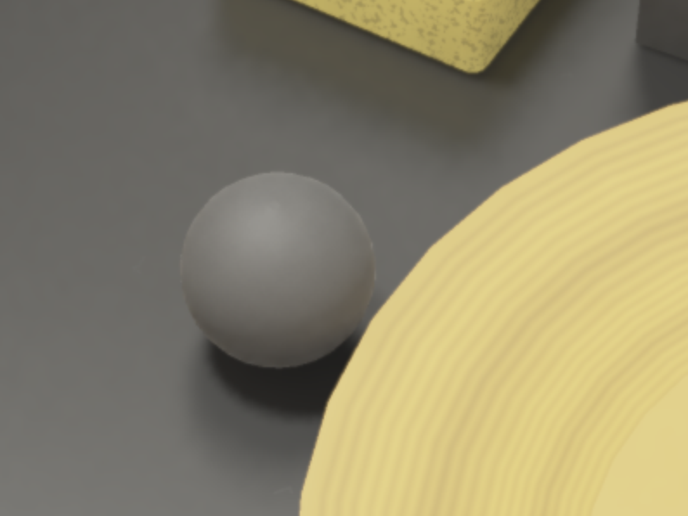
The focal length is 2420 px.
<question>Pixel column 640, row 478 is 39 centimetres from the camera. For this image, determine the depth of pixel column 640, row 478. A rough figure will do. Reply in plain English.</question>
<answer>That's given as 39 centimetres.</answer>
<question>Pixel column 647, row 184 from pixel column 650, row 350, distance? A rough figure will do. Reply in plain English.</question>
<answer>It comes to 3 centimetres.</answer>
